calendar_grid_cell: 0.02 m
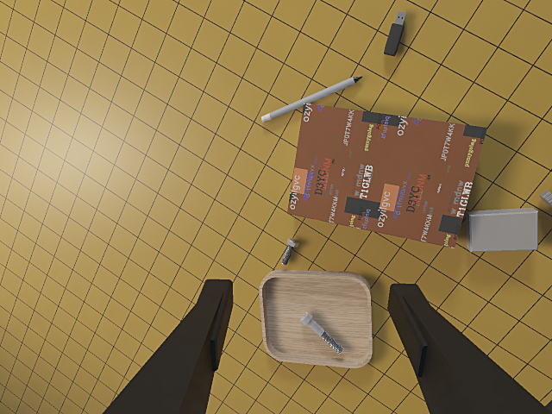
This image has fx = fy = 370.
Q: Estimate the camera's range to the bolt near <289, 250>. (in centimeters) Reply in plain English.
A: Around 45.1cm.
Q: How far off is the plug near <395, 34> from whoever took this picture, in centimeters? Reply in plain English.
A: Roughly 37.4cm.
